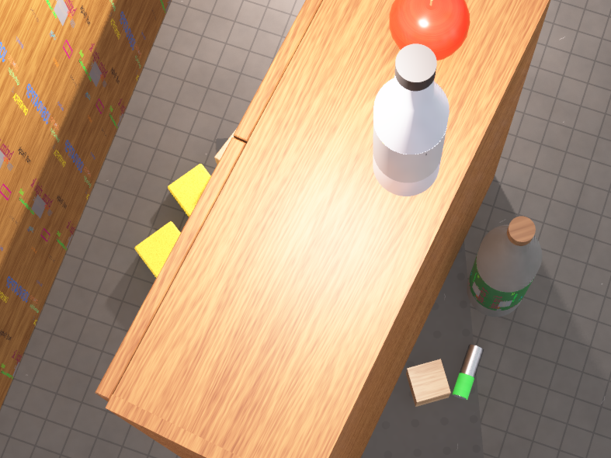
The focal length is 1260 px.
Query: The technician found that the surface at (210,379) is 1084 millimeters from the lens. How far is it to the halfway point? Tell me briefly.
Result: It works out to 542 millimeters.
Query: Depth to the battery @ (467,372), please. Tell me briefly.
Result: 1630 millimeters from the camera.
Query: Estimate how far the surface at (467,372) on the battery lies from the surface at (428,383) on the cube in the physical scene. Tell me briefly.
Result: I get 61 millimeters.
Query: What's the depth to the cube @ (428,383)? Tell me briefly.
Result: 1604 millimeters.
